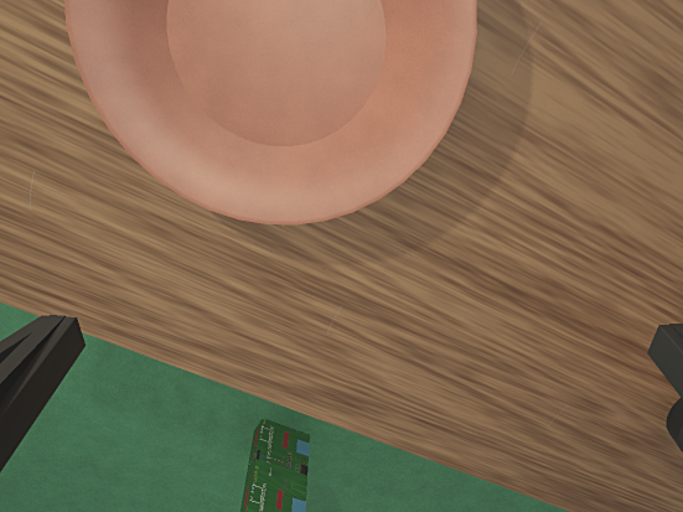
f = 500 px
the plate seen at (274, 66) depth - 267 mm.
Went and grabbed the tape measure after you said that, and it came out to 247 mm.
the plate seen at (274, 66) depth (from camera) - 247 mm.
